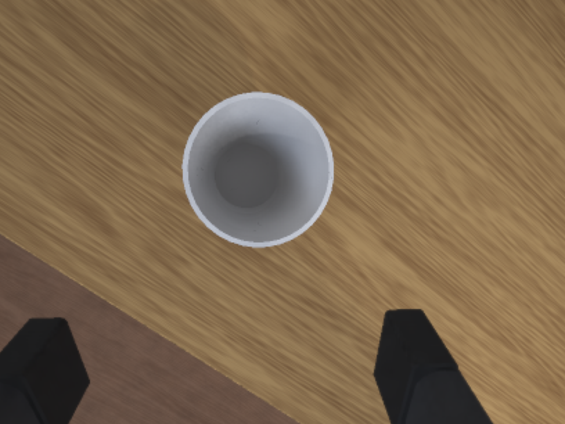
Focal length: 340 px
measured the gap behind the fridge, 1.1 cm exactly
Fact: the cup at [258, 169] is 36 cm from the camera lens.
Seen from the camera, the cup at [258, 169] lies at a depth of 36 cm.
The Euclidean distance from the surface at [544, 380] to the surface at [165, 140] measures 57.3 cm.
